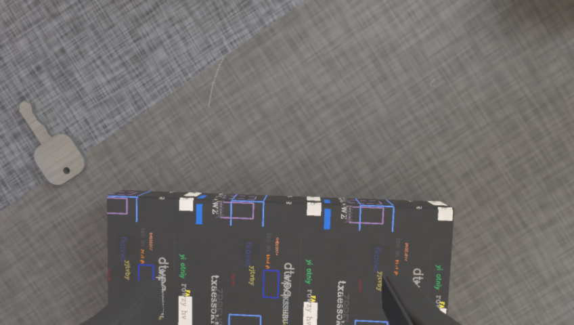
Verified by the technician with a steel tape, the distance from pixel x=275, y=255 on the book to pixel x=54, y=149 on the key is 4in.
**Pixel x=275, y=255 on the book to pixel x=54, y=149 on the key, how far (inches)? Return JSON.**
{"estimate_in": 4}

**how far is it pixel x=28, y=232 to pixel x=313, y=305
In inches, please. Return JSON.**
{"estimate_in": 5}

